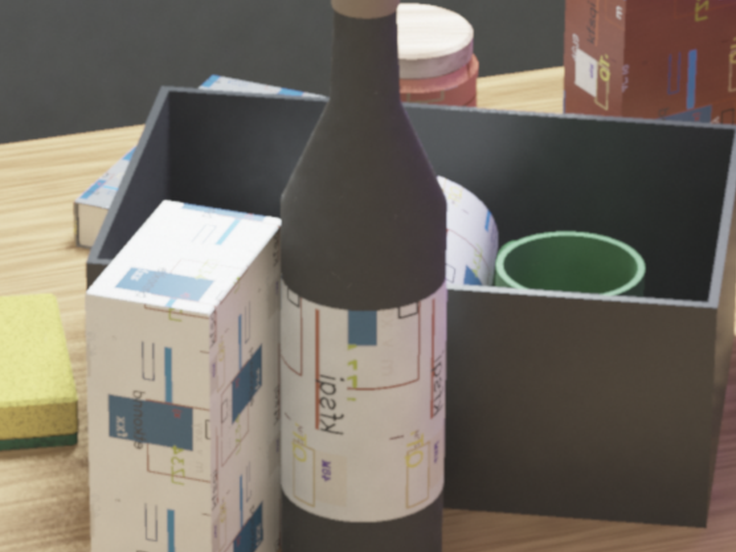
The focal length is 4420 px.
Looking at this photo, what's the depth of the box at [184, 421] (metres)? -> 1.97 meters
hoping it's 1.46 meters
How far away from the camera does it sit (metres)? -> 1.97 meters
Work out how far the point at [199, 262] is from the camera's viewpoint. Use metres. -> 1.98 meters
